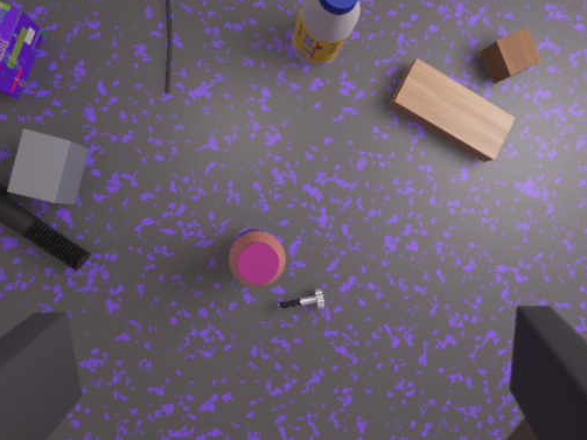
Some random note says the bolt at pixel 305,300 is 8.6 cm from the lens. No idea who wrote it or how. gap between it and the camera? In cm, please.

49.2 cm.

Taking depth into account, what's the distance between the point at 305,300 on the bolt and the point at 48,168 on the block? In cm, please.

23.6 cm.

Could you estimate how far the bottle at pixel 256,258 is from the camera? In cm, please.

39.4 cm.

